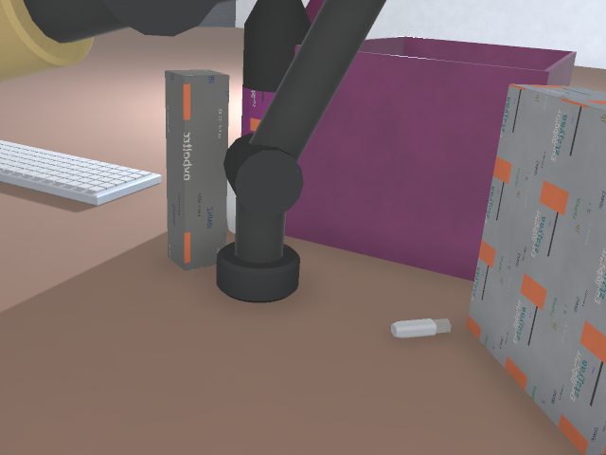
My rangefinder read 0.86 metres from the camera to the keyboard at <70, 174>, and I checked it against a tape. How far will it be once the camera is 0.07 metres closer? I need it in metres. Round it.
0.79 metres
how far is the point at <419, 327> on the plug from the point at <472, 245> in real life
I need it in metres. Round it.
0.15 metres
